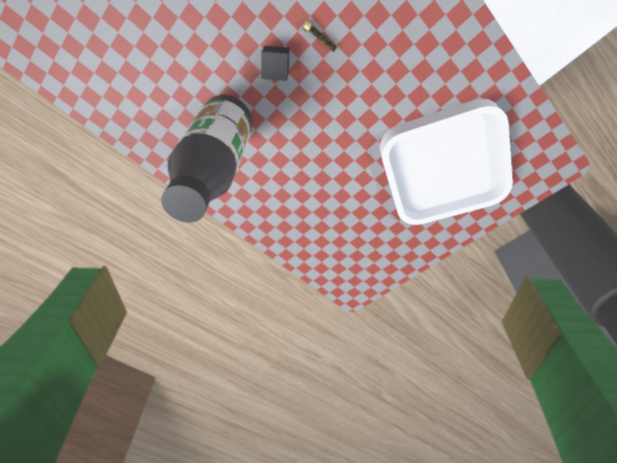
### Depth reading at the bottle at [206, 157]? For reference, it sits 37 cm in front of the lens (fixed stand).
37 cm

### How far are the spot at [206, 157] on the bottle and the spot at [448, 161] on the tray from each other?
32.9 cm

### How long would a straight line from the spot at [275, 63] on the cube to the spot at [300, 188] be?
18.5 cm

